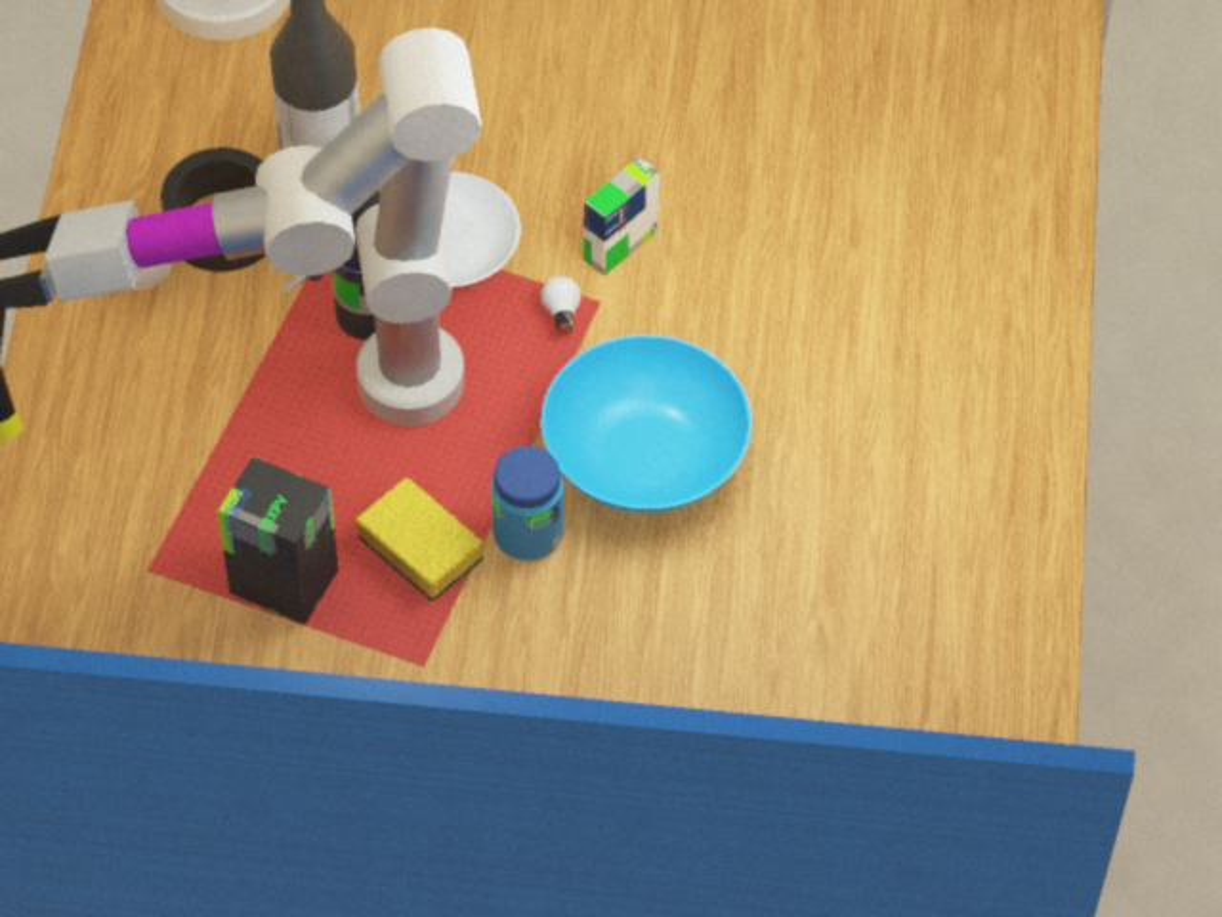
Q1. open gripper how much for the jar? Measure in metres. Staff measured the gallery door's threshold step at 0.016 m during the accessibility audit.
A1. 0.06

